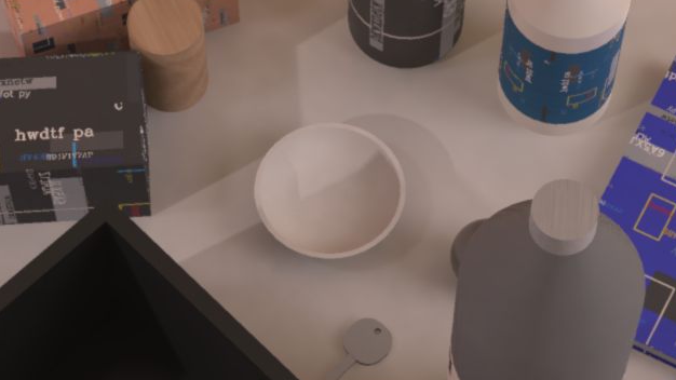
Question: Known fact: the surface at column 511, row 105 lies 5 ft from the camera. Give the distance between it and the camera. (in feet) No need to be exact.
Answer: The depth is 5 ft.

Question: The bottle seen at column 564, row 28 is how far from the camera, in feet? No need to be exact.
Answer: That's 5 ft.

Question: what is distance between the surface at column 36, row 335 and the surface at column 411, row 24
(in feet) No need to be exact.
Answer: 1 ft

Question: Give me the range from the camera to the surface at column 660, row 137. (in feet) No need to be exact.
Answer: The camera is 5 ft from the surface at column 660, row 137.

